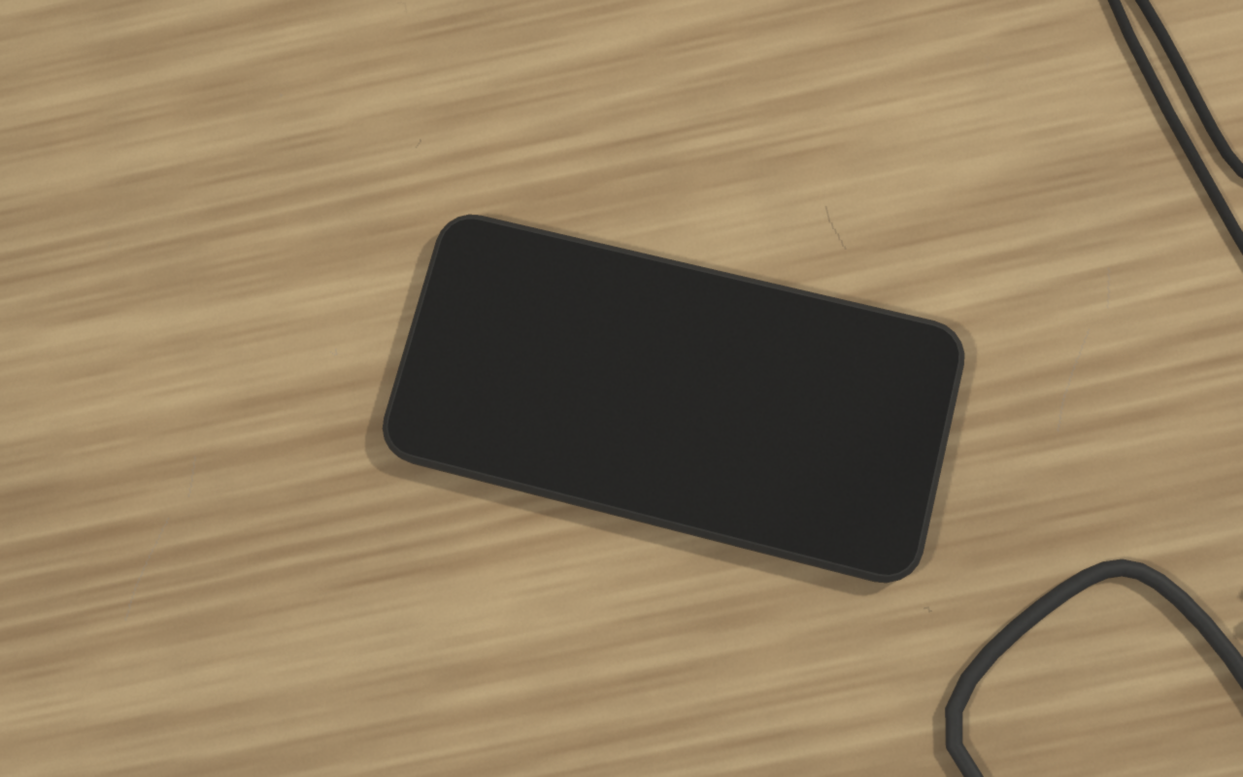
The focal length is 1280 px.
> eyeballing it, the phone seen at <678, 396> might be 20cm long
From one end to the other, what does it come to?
Approx. 15.6cm
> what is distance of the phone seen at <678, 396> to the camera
Approx. 36.4cm
